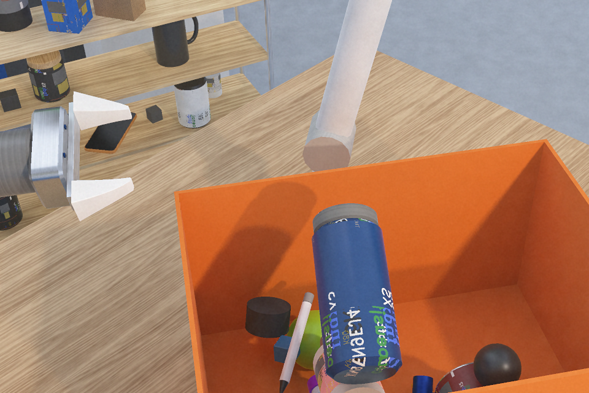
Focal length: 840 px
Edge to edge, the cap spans 4.8 cm.
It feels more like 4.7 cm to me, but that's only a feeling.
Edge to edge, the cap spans 4.8 cm.
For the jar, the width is 6.4 cm.
